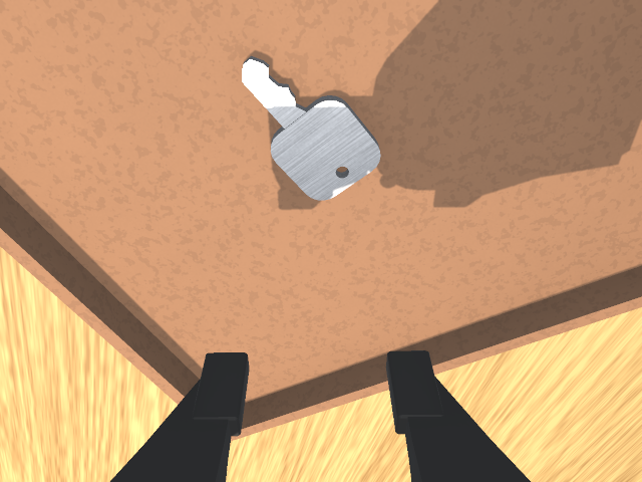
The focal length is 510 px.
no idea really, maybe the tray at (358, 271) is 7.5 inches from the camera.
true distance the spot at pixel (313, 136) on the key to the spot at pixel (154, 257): 2.8 inches
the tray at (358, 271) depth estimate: 7.2 inches
